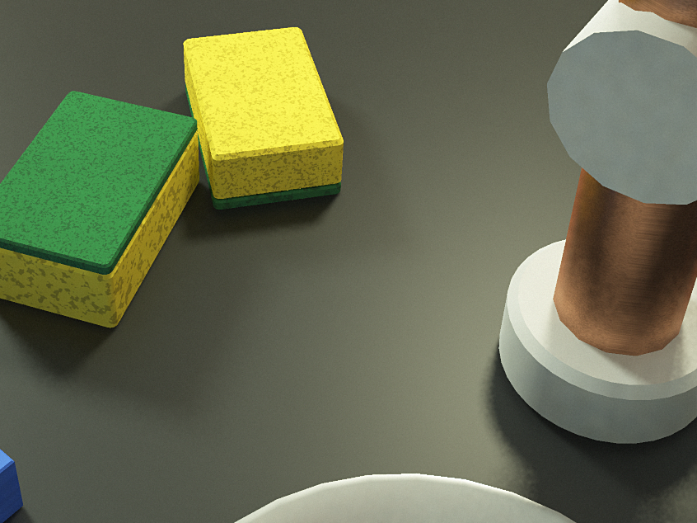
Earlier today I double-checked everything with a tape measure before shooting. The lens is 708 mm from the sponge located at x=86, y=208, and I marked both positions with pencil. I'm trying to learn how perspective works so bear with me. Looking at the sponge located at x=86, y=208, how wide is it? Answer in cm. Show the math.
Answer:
Distance: about 70.8 cm (your figure)
Edge pixels: (15, 164), (161, 247)
Size in the image = sqrt((161 - 15)^2 + (247 - 164)^2) = 168 px
Focal length: about 1260 px
True size = distance * size in the image / focal length = 70.8 * 168 / 1260 = 9.4 cm
